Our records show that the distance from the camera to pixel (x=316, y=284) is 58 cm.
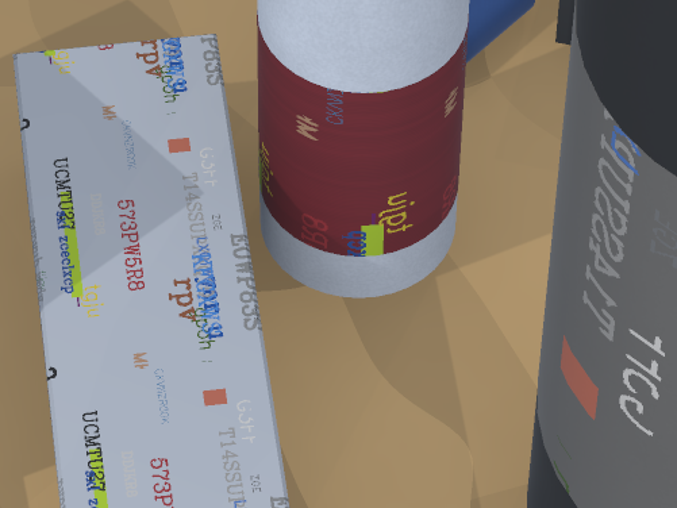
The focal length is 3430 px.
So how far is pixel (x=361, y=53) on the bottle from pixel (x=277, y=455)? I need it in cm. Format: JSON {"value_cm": 6.3}
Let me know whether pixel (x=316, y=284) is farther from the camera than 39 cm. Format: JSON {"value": true}
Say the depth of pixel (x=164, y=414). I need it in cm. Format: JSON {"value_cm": 53}
